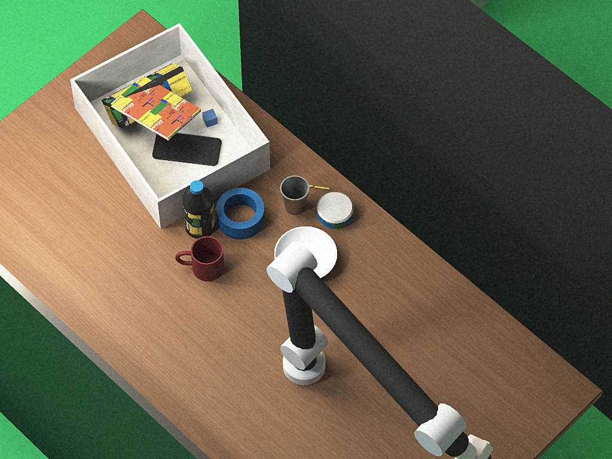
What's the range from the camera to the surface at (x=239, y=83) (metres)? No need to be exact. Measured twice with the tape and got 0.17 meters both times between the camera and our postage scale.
5.9 meters.
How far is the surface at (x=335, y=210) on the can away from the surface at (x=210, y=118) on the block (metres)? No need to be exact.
0.4 meters.
